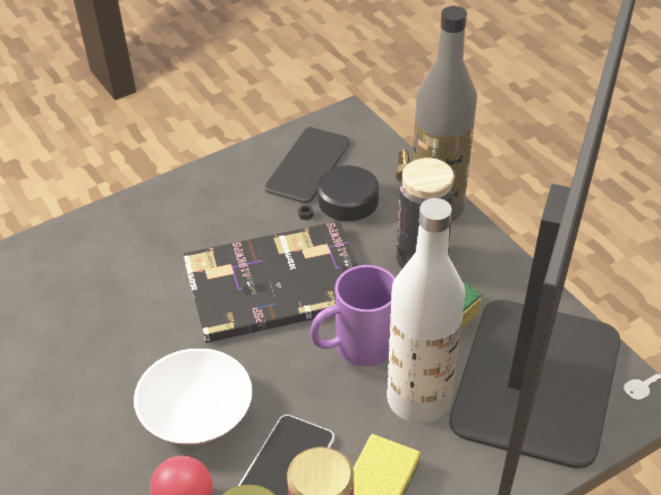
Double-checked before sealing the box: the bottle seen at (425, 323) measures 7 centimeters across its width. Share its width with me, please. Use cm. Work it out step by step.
Actual size = 7.0 cm (from the question)
Answer: 7.0 cm
